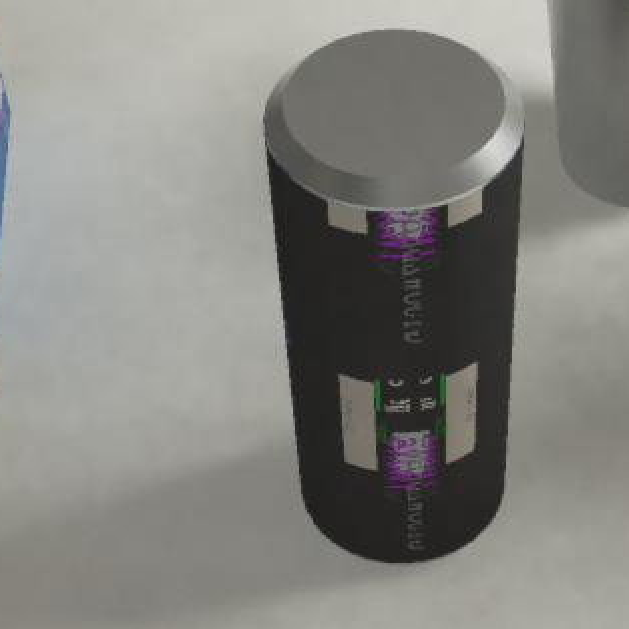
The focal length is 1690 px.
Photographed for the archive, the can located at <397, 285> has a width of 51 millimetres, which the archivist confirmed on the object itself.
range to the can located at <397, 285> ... 346 millimetres
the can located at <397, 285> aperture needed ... 51 millimetres
